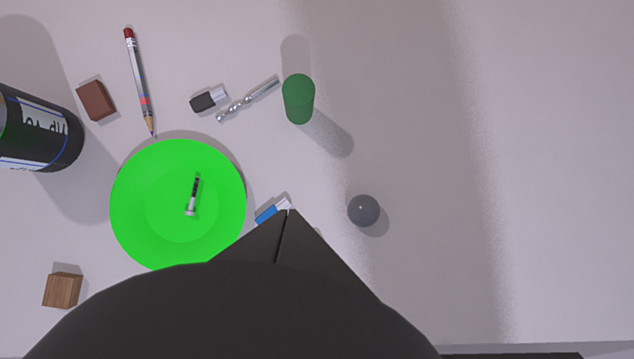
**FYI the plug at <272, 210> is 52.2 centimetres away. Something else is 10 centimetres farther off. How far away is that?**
62.2 centimetres

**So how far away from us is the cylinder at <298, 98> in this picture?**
~44.2 centimetres

